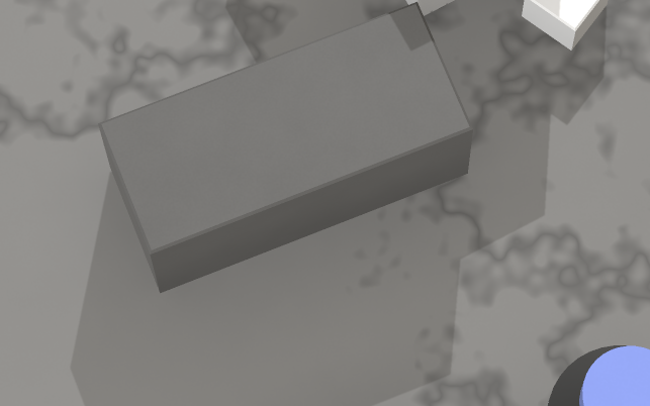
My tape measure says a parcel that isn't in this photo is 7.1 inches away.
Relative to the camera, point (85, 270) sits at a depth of 39.9 inches.
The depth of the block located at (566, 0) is 40 inches.
